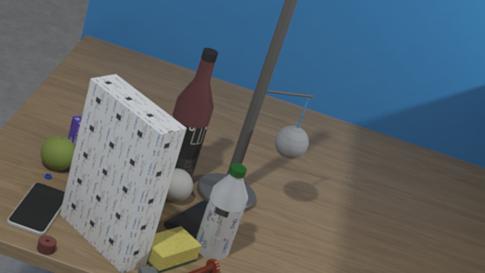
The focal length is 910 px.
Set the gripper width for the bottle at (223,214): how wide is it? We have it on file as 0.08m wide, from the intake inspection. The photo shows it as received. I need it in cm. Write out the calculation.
True size ~ 8.0 cm (as stated)
No estimate is needed, so the answer is 8.0 cm.
